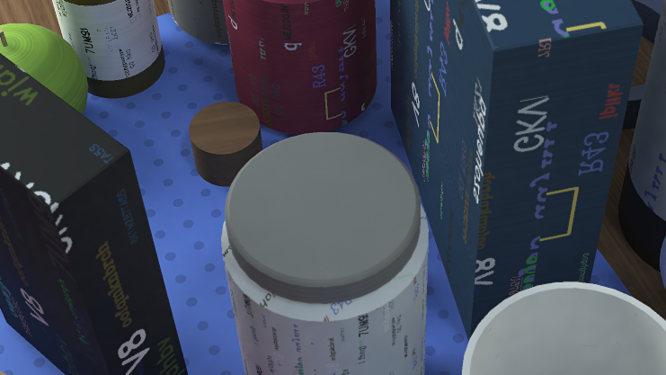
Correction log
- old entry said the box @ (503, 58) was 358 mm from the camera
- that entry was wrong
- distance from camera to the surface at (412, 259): 477 mm.
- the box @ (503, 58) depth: 455 mm.
